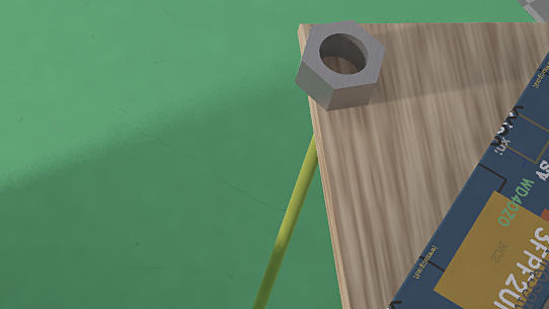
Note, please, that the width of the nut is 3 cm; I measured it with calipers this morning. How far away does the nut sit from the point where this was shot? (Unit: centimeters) The camera is 67.5cm from the nut.
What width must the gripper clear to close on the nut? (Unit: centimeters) 3cm
